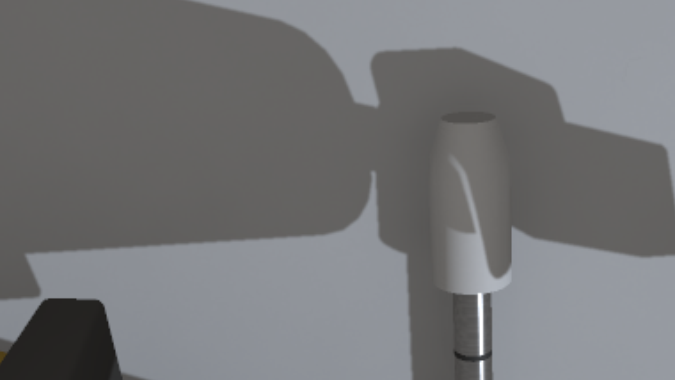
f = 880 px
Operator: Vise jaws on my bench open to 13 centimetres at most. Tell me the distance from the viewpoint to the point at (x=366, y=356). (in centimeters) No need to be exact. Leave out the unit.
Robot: 15
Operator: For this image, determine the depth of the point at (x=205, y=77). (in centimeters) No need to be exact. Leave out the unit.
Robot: 14
